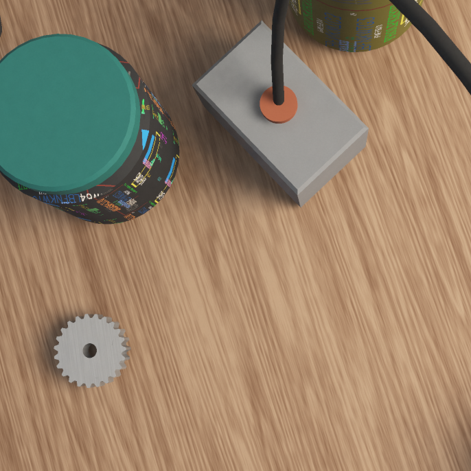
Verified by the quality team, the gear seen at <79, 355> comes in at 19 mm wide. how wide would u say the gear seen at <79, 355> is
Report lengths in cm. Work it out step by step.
Real size ~ 1.9 cm (given)
There's nothing to calculate: the width is 1.9 cm.
